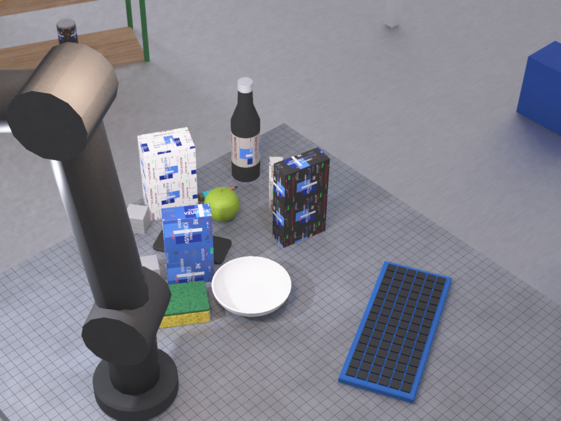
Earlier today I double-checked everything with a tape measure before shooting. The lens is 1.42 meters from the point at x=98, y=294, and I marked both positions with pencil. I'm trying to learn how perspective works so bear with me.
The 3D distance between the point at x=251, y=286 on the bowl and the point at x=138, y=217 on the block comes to 0.27 meters.
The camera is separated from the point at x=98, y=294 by 1.42 meters.
